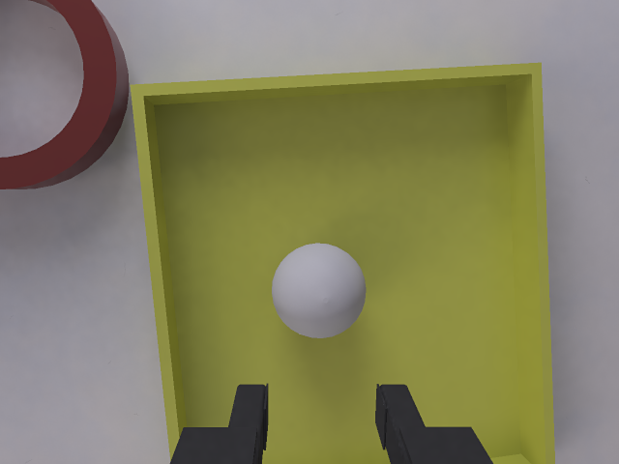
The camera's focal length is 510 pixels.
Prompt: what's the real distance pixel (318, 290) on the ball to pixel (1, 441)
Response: 181 millimeters.

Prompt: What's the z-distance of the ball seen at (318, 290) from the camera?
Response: 222 millimeters.

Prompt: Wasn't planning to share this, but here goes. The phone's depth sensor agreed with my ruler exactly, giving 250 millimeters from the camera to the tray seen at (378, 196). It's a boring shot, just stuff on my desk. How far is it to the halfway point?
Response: 125 millimeters.

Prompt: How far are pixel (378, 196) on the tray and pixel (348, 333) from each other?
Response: 69 millimeters.

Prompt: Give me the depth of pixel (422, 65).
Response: 250 millimeters.

